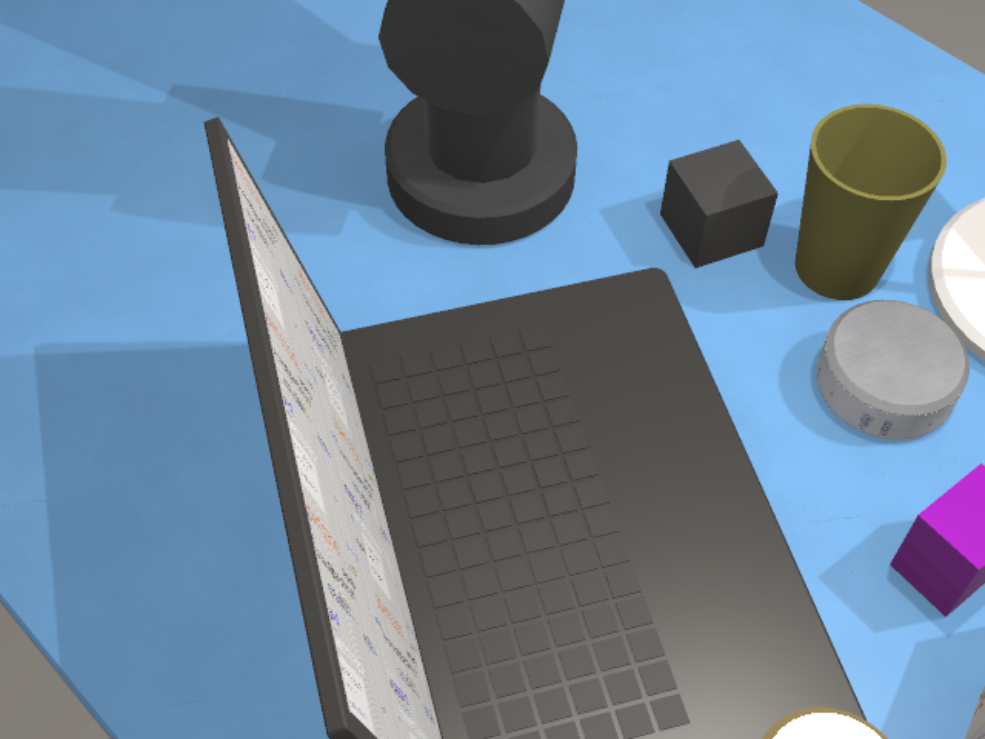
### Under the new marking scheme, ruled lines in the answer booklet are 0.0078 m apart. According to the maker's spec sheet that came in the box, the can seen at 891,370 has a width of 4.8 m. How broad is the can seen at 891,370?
About 0.083 m, going by the photo. Is 4.8 m a typo?

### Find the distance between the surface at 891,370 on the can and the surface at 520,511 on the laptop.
About 0.236 m, straight-line.

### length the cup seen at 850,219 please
My estimate is 0.122 m.

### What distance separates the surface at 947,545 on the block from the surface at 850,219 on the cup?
Approximately 0.204 m.

